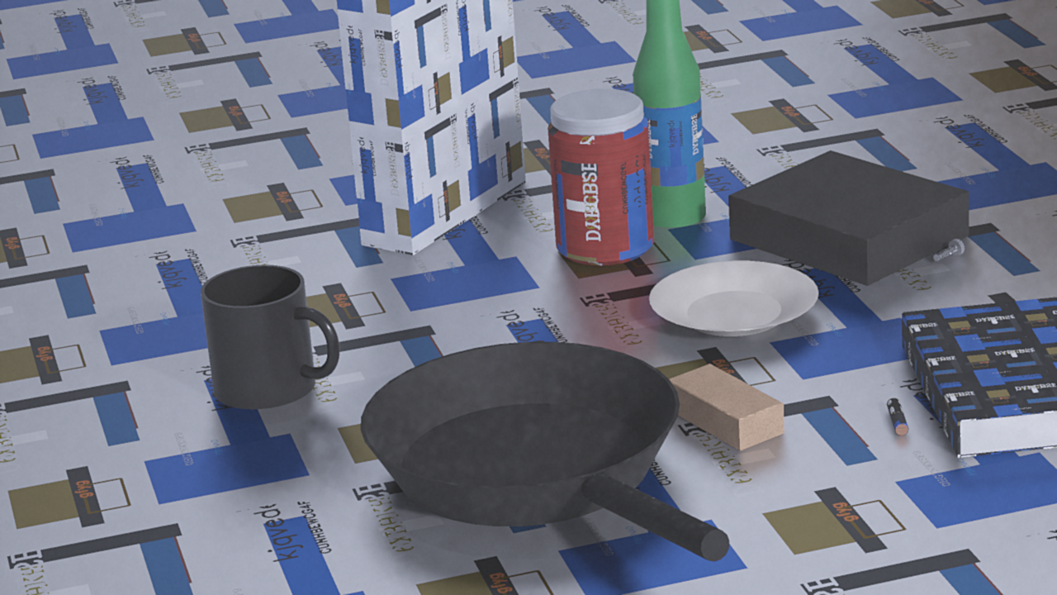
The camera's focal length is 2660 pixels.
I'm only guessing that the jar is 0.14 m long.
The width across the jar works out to 0.09 m.
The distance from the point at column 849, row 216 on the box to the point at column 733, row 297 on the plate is 0.13 m.
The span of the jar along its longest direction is 0.15 m.
